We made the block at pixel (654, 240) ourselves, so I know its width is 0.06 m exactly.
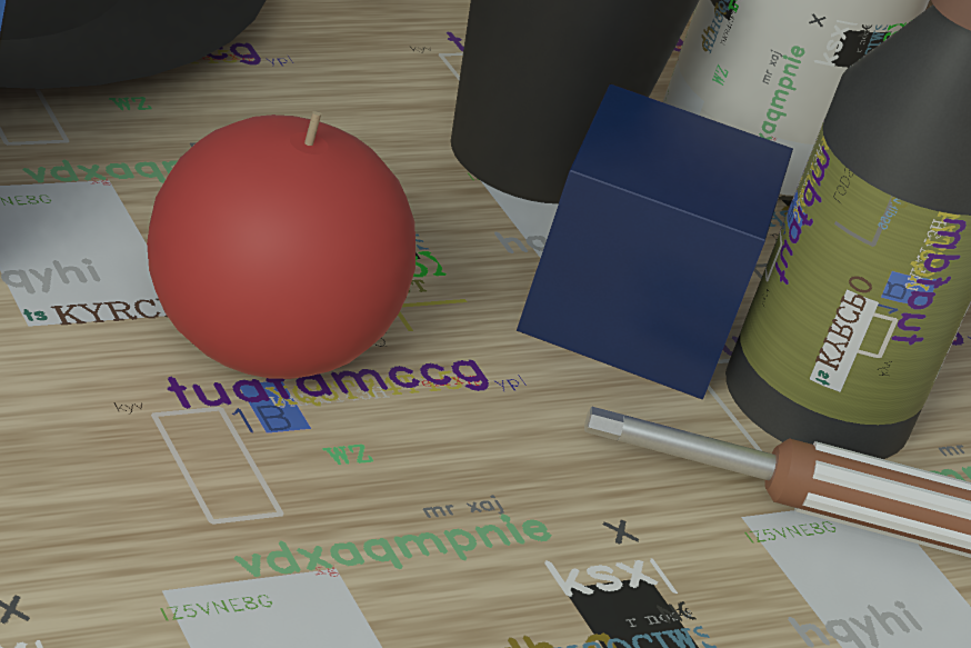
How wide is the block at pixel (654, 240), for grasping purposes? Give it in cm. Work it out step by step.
Real span ~ 6.0 cm (as stated)
There's nothing to calculate: the width is 6.0 cm.
